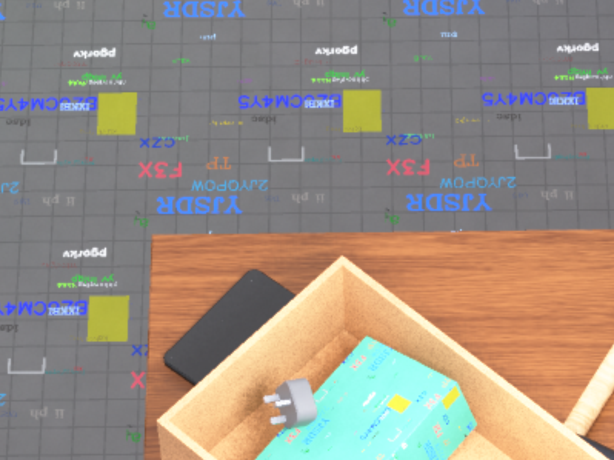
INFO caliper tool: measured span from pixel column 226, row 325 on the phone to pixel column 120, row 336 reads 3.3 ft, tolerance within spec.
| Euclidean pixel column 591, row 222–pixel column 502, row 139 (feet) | 0.6 |
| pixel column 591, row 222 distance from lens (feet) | 14.5 |
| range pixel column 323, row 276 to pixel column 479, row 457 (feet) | 0.8 |
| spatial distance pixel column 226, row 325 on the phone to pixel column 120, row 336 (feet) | 3.3 |
